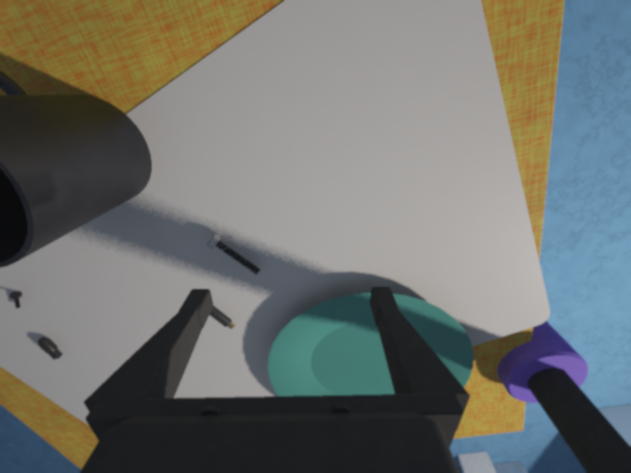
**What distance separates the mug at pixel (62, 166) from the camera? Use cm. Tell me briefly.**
Somewhere near 16 centimeters.

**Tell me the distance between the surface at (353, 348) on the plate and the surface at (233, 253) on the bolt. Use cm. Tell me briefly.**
About 18.1 centimeters.

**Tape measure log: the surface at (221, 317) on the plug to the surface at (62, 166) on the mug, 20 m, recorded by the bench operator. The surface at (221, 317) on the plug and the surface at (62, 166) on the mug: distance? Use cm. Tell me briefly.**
It looks closer to 20.5 centimeters, so I'd double-check that 20 m.

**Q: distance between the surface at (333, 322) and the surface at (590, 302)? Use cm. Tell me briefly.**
I get 162.7 centimeters.

